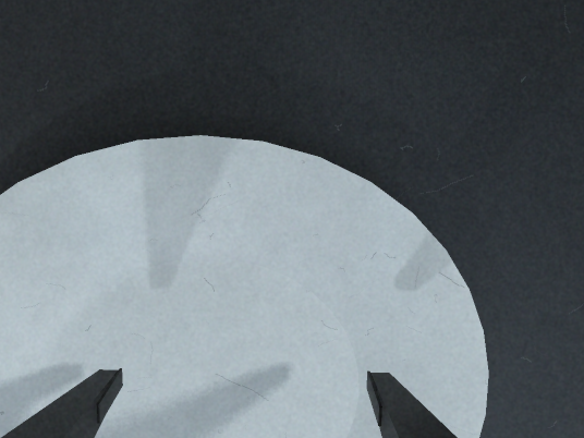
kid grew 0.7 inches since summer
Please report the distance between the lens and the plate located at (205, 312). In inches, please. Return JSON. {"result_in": 7.3}
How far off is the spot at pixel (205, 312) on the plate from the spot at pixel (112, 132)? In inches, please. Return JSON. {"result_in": 2.6}
